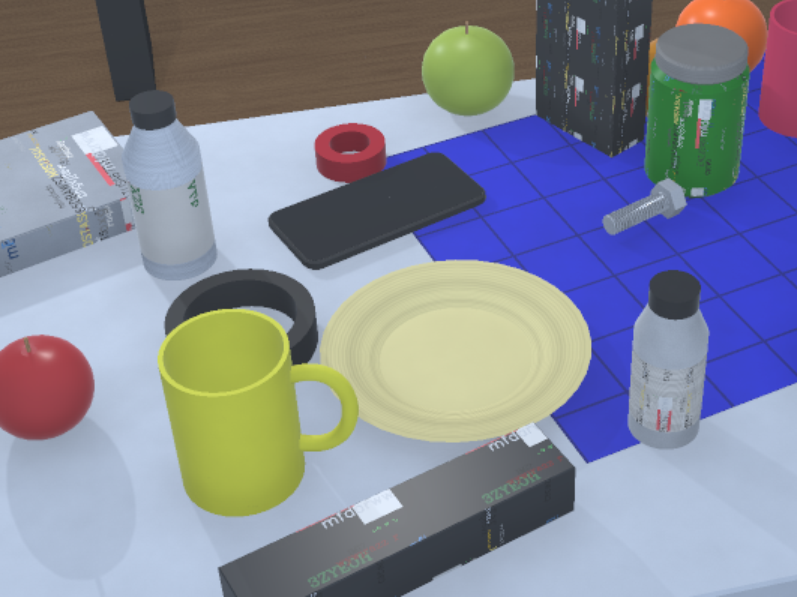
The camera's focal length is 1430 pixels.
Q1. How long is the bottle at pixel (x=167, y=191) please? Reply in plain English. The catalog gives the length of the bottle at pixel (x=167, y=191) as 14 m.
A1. Roughly 14 centimetres. The 14 m figure must have the wrong number or unit.

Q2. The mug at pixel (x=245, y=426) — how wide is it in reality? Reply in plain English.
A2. Around 11.7 centimetres across.

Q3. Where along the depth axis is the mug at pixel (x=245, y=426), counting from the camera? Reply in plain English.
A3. It's 80.7 centimetres away.

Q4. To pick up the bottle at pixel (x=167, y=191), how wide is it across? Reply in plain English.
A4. Close to 5.2 centimetres.

